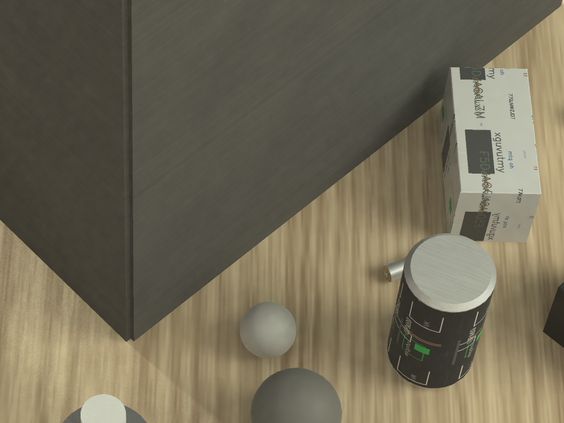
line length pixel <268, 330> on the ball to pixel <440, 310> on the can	0.14 meters
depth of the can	1.35 meters
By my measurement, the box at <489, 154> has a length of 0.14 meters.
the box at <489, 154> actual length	0.14 meters
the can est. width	0.06 meters
